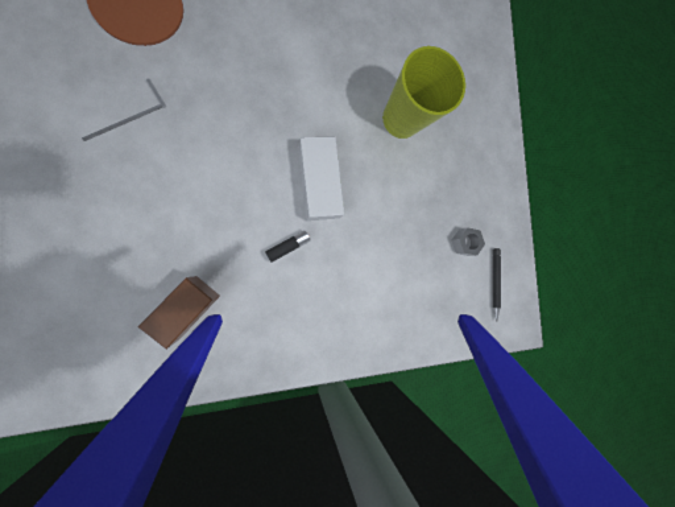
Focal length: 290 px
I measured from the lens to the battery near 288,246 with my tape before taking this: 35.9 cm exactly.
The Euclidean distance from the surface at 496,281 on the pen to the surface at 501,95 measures 28.9 cm.
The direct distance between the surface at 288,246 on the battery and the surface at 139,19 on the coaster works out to 32.1 cm.
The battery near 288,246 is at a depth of 35.9 cm.
